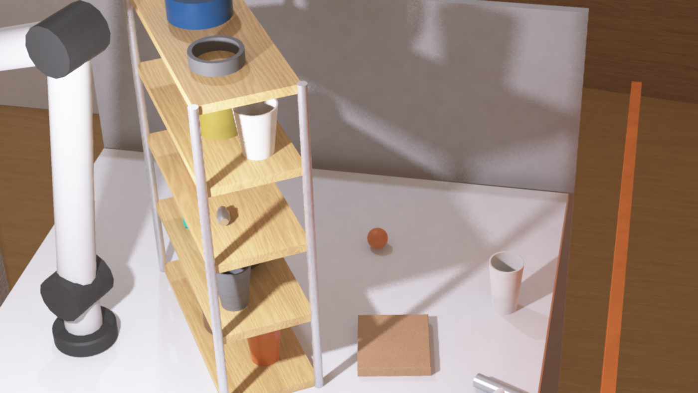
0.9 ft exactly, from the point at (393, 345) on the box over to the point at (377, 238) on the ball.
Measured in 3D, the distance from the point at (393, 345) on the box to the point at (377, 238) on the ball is 0.9 ft.
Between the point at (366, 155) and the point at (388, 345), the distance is 1.8 ft.
